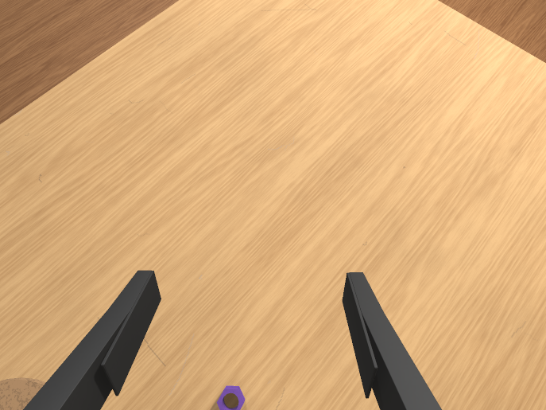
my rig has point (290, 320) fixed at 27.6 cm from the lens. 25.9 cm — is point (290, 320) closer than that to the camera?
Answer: No
